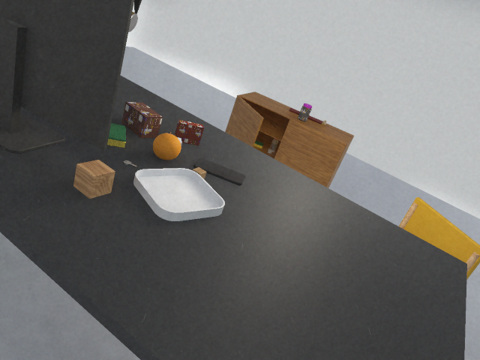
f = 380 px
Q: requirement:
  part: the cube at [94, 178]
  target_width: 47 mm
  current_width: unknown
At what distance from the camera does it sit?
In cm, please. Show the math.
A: Actual size ≈ 8.1 cm
Edges: (75, 176), (112, 182)
Size in pixels = √((112 - 75)² + (182 - 176)²) = 37 px
Depth = focal length · actual size / size in pixels = 380 · 8.1 / 37 = 83.2 cm
